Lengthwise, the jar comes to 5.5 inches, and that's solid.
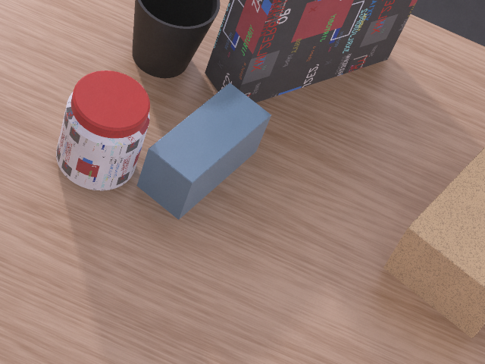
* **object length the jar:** 5.5 inches
